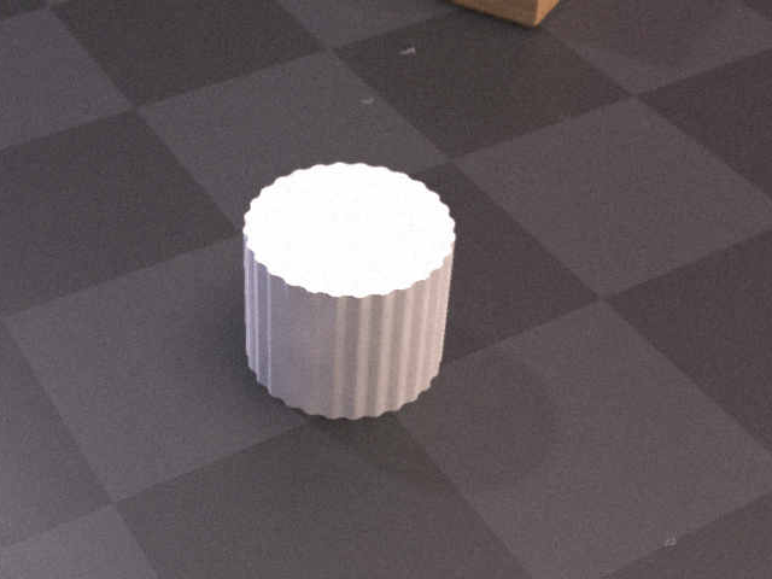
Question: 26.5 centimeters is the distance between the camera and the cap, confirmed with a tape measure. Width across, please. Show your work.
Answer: Depth ≈ 26.5 cm (your figure)
Edges: (245, 291), (448, 291)
Apparent span = 448 − 245 = 203 px
Focal length ≈ 1380 px
Physical span = depth × apparent span ÷ focal length = 26.5 × 203 ÷ 1380 = 3.9 cm
